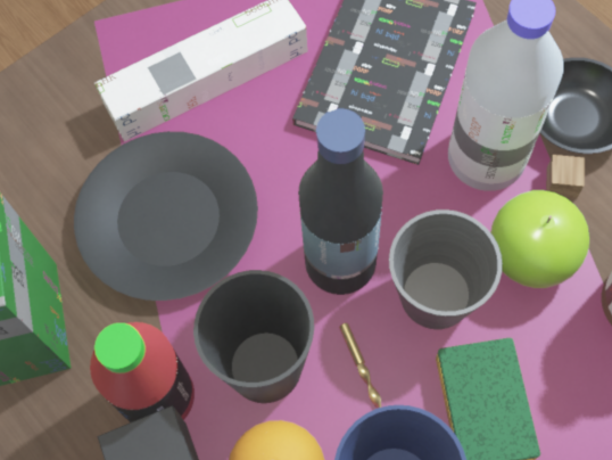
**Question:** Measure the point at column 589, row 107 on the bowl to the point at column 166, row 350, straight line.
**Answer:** ~0.44 m.

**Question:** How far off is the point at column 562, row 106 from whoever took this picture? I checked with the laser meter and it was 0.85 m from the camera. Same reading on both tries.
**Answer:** 0.85 m.

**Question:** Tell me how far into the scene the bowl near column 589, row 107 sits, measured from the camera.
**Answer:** ~0.85 m.

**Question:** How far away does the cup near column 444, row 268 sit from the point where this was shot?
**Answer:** ~0.8 m.

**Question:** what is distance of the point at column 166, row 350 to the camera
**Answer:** ~0.67 m.

